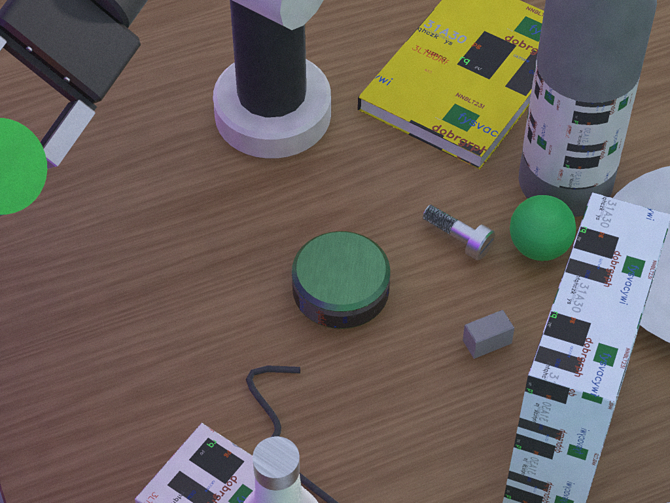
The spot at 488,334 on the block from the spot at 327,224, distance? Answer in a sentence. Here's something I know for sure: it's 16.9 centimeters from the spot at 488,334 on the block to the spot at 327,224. I'll go with the given 16.9 centimeters.
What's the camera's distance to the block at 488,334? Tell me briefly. 109.6 centimeters from the camera.
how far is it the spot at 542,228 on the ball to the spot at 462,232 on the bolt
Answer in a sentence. It comes to 6.6 centimeters.
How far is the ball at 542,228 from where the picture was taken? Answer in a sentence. The camera is 112.6 centimeters from the ball at 542,228.
